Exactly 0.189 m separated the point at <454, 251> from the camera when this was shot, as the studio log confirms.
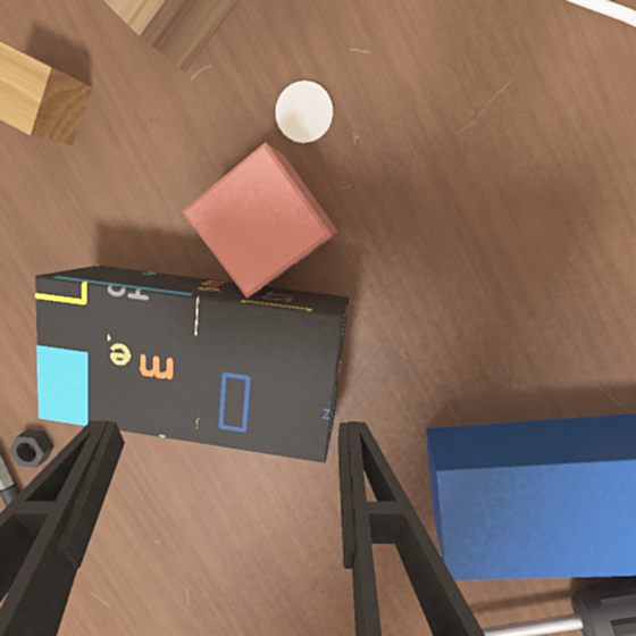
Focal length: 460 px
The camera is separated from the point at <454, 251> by 0.189 m.
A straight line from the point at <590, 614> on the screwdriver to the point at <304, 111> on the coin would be 0.24 m long.
